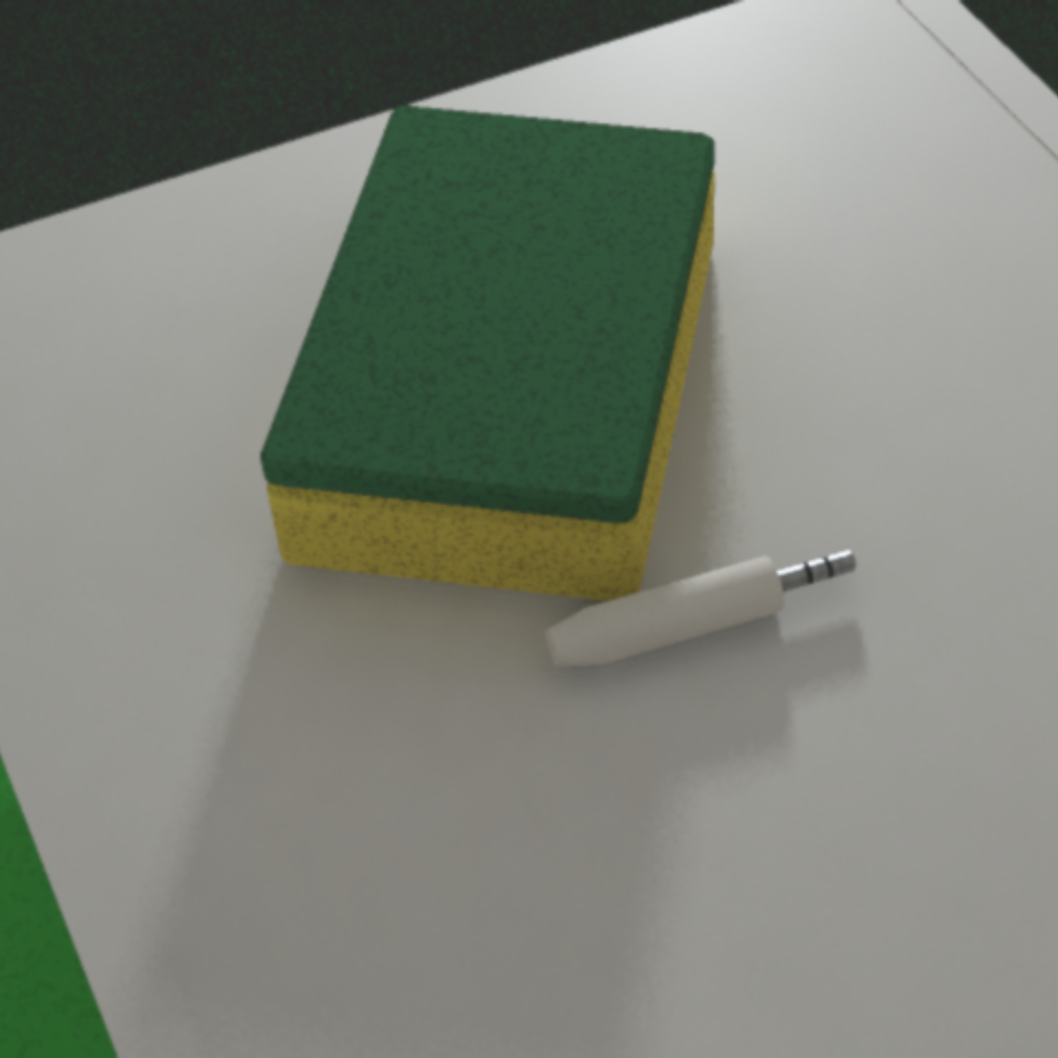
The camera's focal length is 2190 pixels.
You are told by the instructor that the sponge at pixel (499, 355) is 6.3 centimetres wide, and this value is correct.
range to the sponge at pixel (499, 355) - 35.3 centimetres
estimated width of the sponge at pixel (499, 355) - 6.3 centimetres
